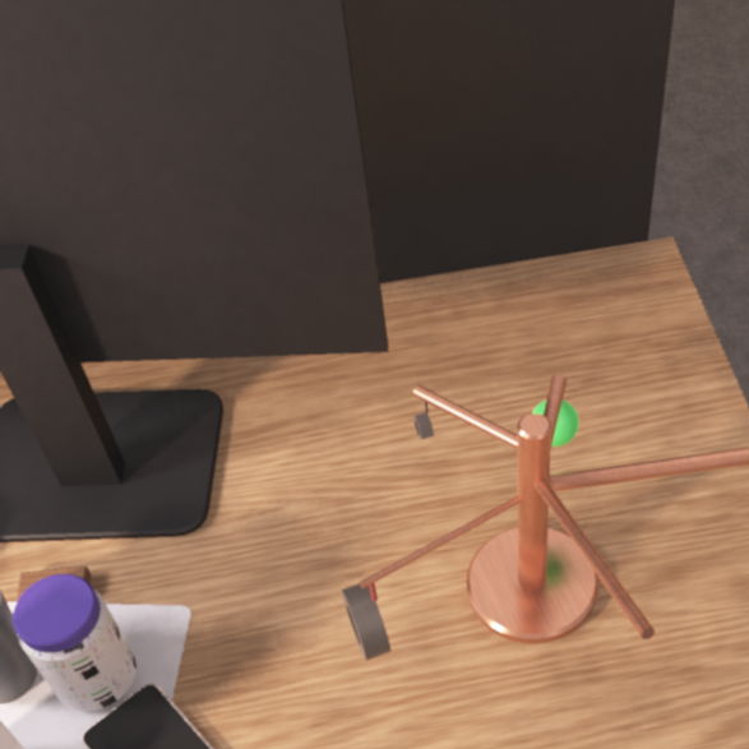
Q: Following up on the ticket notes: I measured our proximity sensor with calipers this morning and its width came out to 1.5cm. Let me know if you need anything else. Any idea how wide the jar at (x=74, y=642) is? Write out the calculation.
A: Depth ≈ 88.2 cm
Edges: (37, 667), (112, 617)
Size in pixels = √((112 − 37)² + (667 − 617)²) = 90 px
Focal length ≈ 1160 px
Real size = depth × size in pixels ÷ focal length = 88.2 × 90 ÷ 1160 = 6.8 cm
